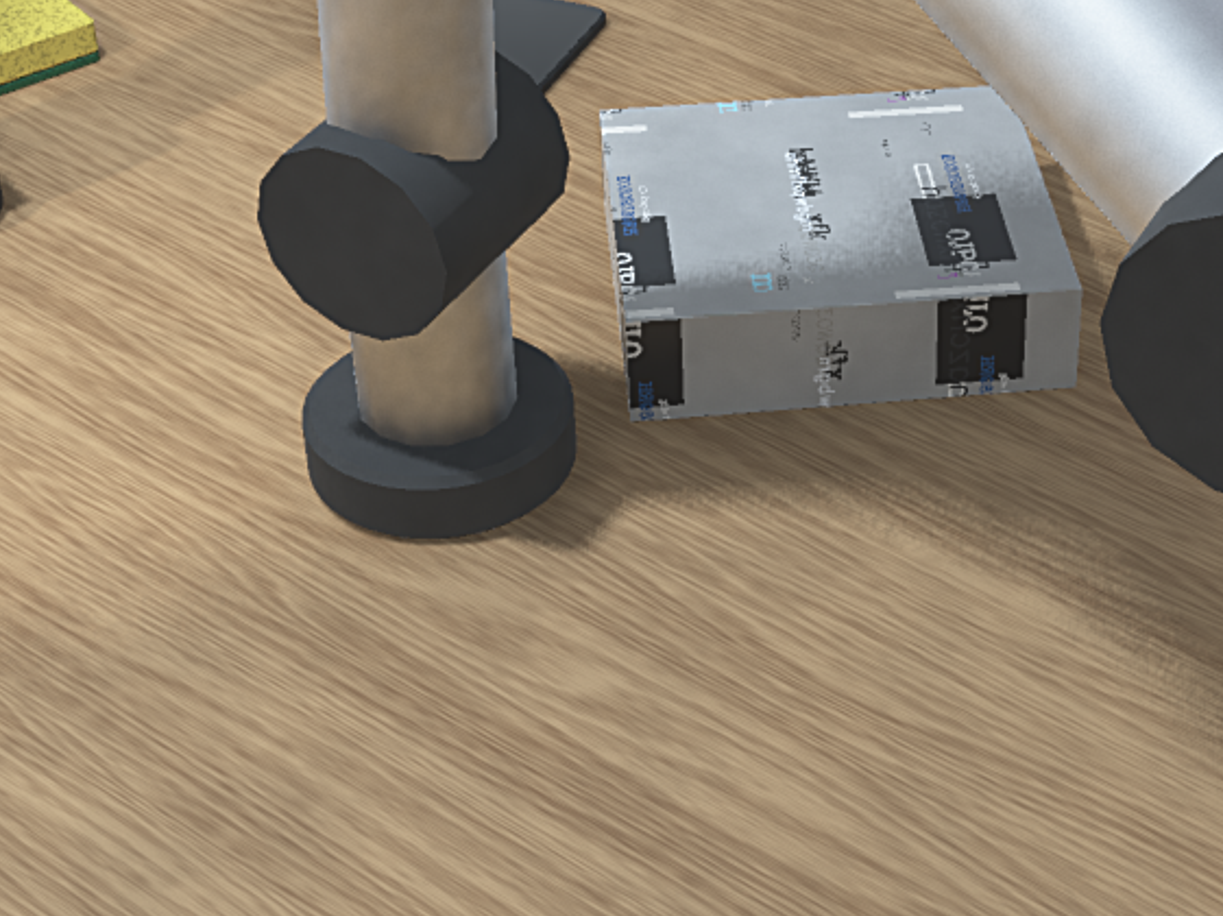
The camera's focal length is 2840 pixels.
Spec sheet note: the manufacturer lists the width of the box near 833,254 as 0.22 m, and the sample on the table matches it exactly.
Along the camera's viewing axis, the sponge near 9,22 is 1.61 m out.
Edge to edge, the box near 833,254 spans 0.22 m.
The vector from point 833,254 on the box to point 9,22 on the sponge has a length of 0.54 m.
